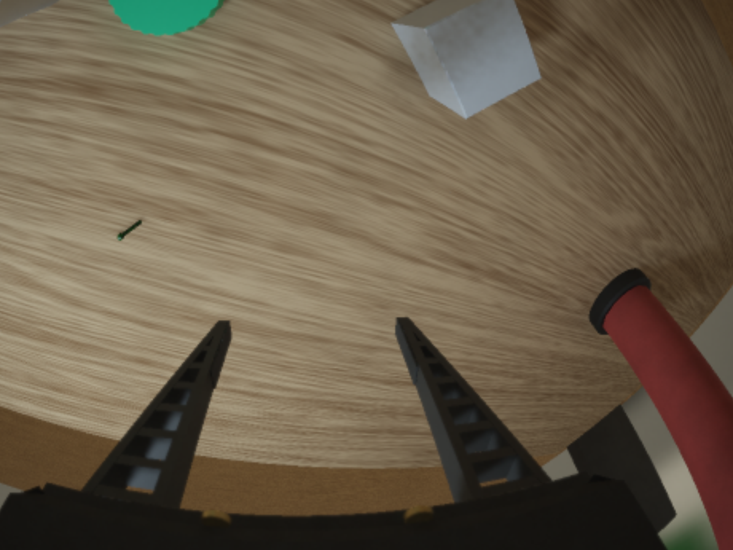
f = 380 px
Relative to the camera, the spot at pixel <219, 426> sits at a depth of 38.1 centimeters.
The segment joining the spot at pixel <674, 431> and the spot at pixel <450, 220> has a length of 29.7 centimeters.
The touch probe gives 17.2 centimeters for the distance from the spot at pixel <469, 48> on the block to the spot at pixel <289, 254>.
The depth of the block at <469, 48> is 14.7 centimeters.
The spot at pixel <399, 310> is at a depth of 31.6 centimeters.
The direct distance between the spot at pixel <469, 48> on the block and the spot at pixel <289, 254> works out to 17.2 centimeters.
